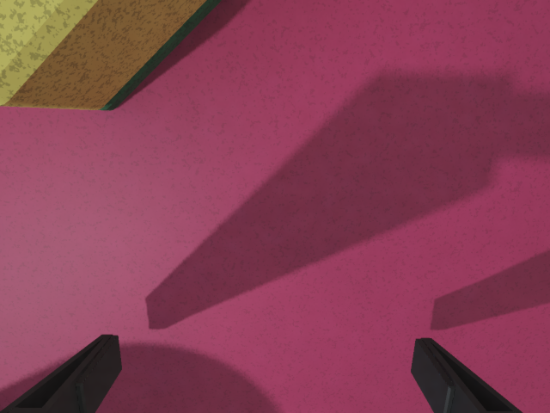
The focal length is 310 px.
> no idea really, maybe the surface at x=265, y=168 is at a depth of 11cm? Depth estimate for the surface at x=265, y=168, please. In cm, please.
9
